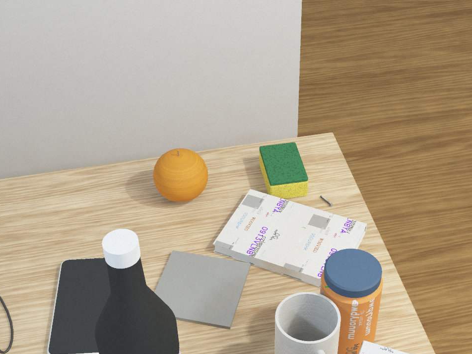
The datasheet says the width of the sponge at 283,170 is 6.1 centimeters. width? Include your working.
Real size ≈ 6.1 cm, as given
So the width is 6.1 cm.
